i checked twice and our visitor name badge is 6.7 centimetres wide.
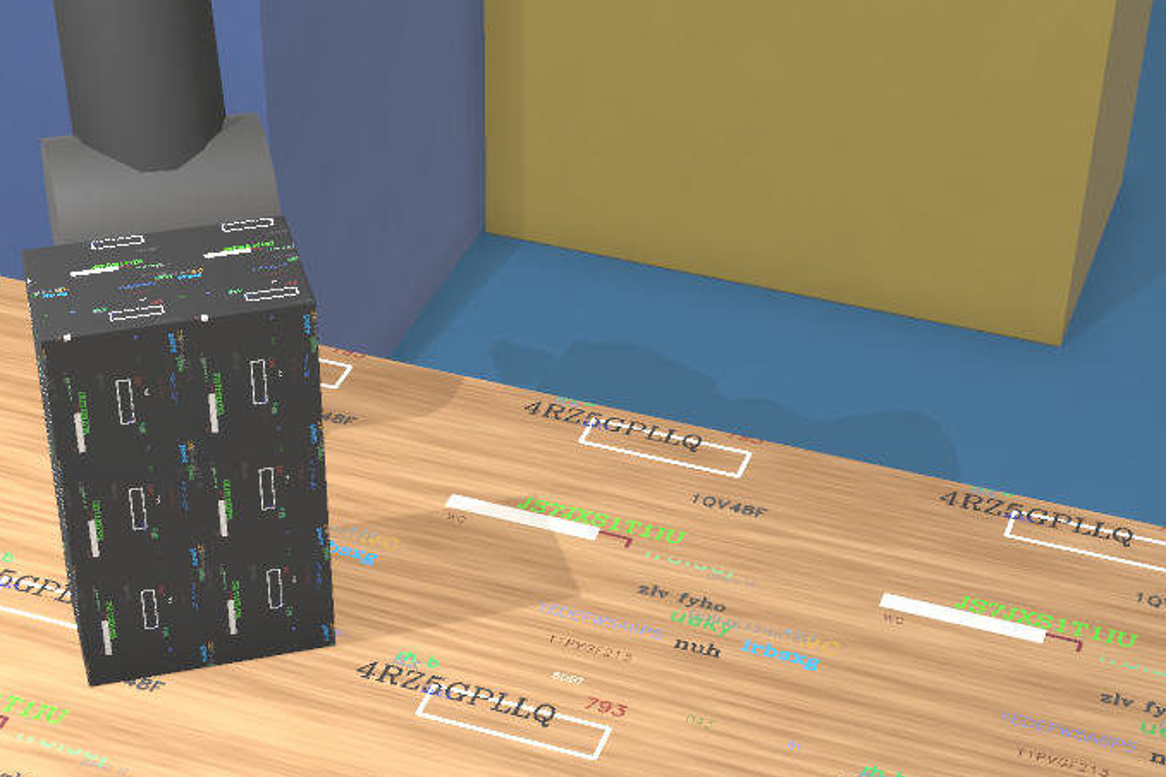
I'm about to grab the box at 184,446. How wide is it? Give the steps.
Depth ≈ 98.5 cm
Edge pixels: (51, 469), (322, 431)
Size in pixels = √((322 − 51)² + (469 − 431)²) = 274 px
Focal length ≈ 2590 px
True size = depth × size in pixels / focal length = 98.5 × 274 / 2590 = 10.4 cm
